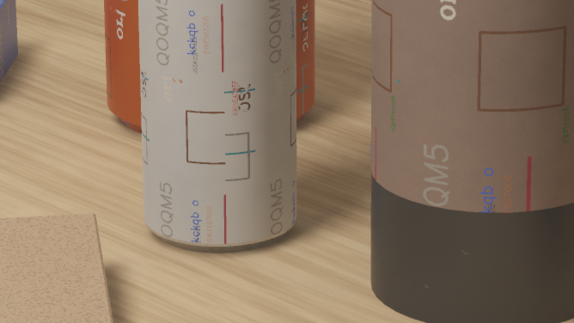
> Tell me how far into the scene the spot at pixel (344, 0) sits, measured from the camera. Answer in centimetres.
114.3 centimetres
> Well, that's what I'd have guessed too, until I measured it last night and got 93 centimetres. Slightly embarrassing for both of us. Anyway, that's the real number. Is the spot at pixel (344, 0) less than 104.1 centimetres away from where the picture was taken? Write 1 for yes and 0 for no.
1
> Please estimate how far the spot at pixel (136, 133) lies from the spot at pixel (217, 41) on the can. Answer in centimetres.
12.2 centimetres
